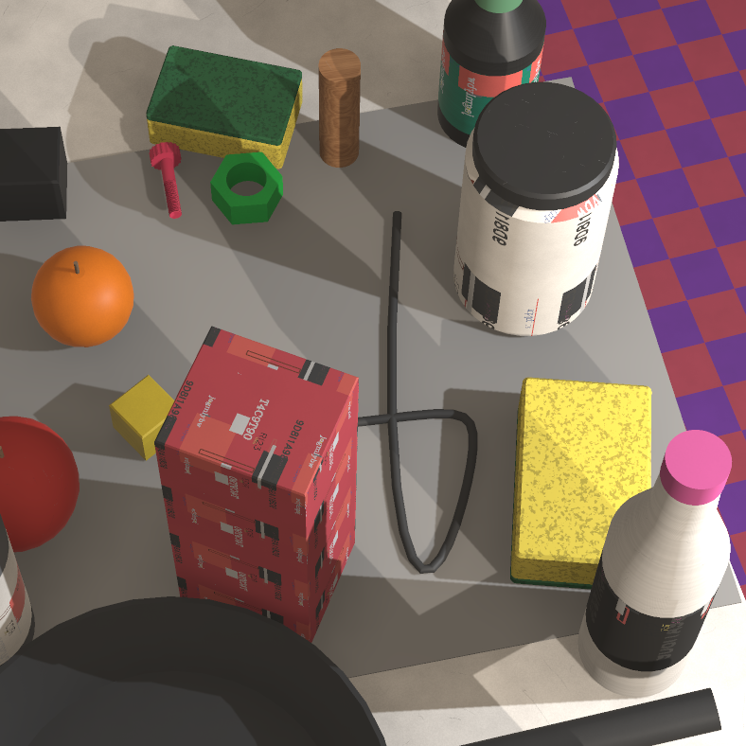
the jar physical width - 0.081 m.
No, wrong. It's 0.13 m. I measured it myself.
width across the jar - 0.13 m.
